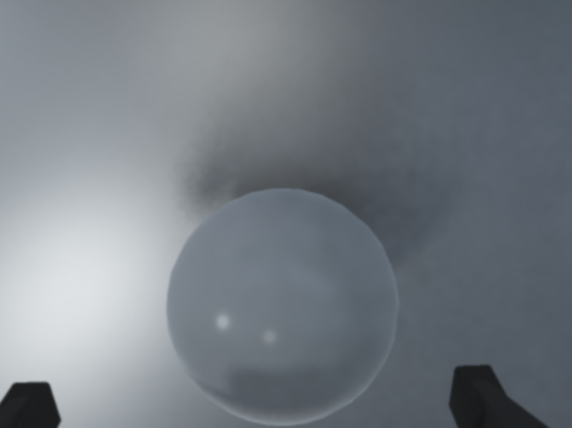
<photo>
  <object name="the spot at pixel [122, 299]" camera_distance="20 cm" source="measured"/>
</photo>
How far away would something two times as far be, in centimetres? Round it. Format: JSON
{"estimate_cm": 40}

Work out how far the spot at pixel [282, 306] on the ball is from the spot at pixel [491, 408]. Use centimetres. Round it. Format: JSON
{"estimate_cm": 6}

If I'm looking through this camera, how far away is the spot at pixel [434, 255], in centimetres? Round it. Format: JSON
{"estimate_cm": 19}

